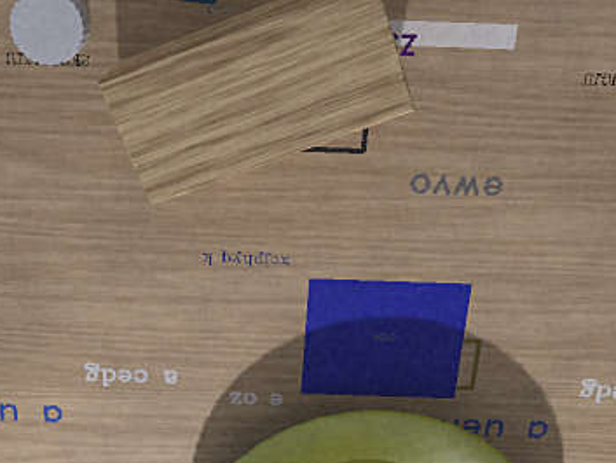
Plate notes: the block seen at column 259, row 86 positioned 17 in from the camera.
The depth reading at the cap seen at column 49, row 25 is 18.3 in.
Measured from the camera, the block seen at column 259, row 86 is 17 in away.
